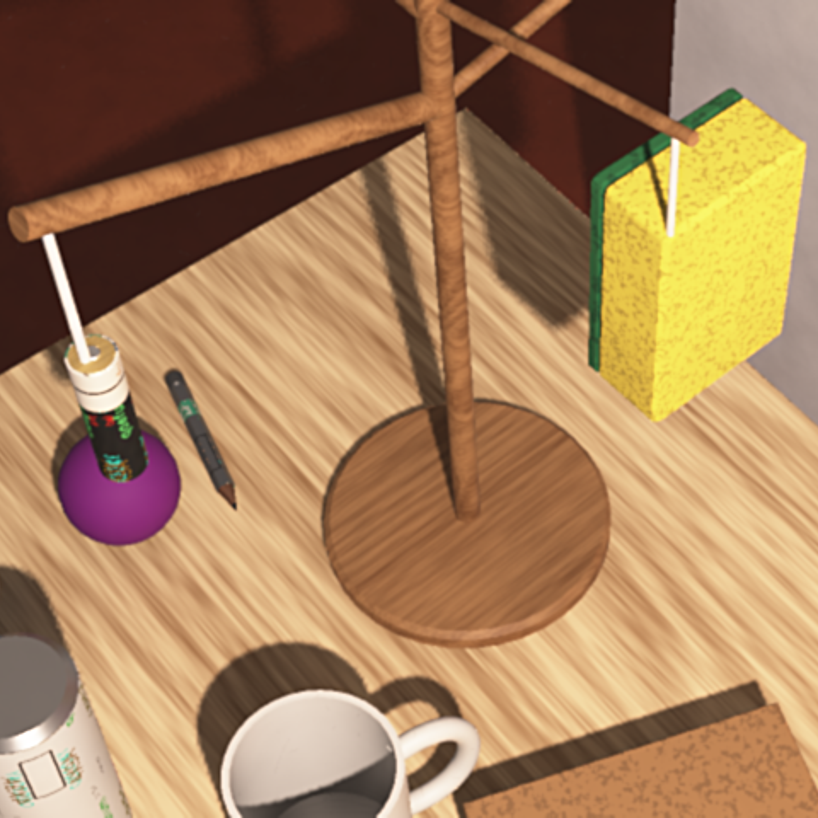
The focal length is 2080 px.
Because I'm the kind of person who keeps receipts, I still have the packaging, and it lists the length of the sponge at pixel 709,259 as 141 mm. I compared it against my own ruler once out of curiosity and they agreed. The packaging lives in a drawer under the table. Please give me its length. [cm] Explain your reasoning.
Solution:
Real size = 14.1 cm (your figure)
There's nothing to calculate: the length is 14.1 cm.
